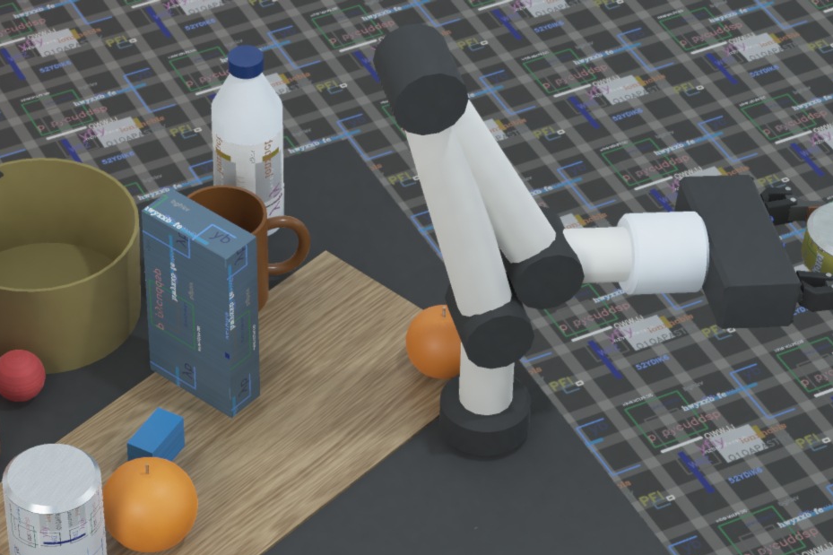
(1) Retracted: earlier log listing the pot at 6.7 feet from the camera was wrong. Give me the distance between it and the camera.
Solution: 8.7 feet
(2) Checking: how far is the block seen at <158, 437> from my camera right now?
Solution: 8 feet
